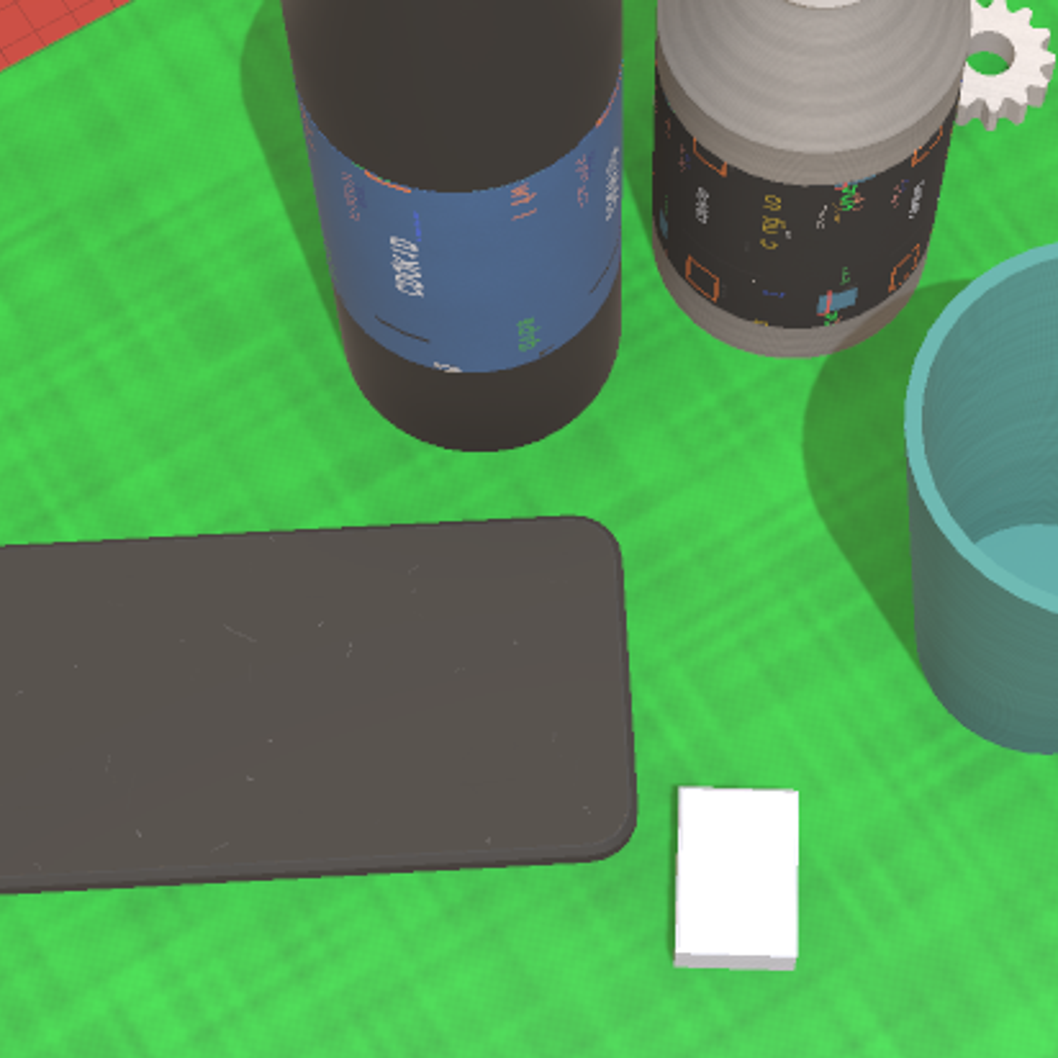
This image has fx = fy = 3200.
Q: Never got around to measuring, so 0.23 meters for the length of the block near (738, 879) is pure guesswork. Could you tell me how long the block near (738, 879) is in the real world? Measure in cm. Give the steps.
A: Distance ≈ 63.0 cm
Edge pixels: (734, 966), (740, 789)
Span in pixels = √((740 - 734)² + (966 - 789)²) = 177 px
Actual span = distance · span in pixels / focal length = 63.0 · 177 / 3200 = 3.5 cm
